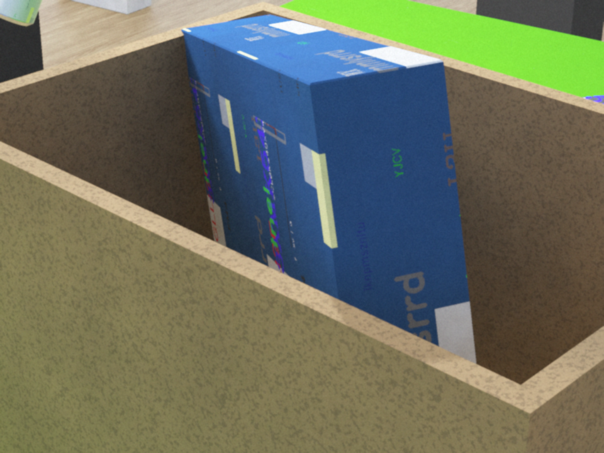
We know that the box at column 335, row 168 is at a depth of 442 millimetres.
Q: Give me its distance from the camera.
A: 442 millimetres
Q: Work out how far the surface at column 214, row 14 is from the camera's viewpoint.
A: 3419 millimetres
